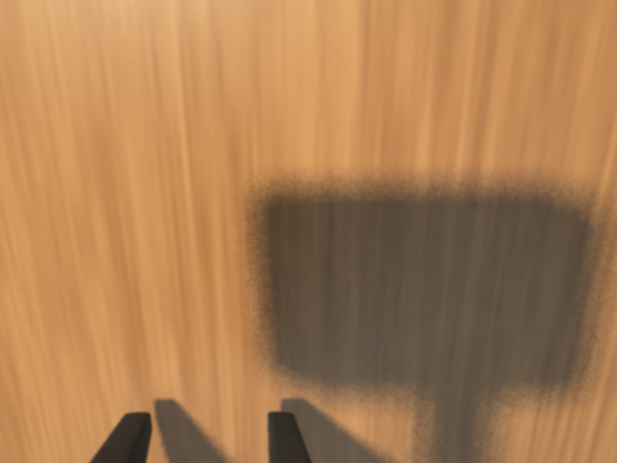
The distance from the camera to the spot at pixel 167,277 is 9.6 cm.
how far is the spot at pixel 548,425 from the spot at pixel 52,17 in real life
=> ~12.7 cm.
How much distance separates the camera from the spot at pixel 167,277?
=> 9.6 cm.
